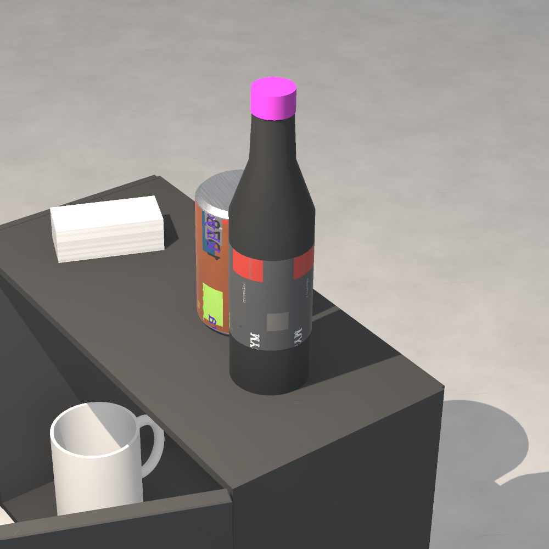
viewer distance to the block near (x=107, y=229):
46.5 inches
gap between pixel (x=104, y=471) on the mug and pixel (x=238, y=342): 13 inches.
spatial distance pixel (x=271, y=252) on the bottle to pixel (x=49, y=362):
17.6 inches
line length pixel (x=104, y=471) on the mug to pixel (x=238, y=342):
13 inches
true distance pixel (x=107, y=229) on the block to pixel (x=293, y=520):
12.9 inches
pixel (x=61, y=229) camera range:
48.7 inches
